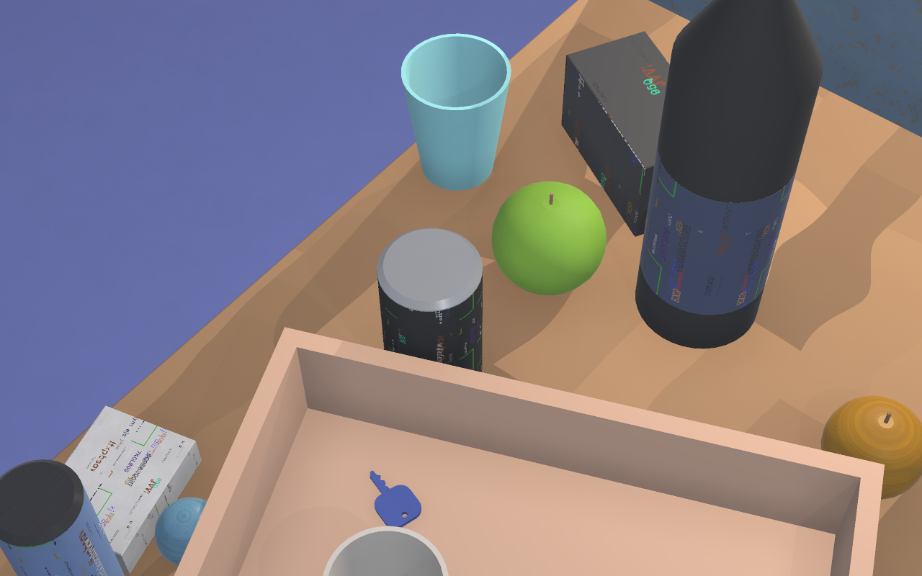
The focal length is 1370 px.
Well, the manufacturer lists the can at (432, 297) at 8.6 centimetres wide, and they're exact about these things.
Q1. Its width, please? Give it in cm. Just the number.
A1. 8.6

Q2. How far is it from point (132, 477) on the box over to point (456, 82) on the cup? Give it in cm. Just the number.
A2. 52.1

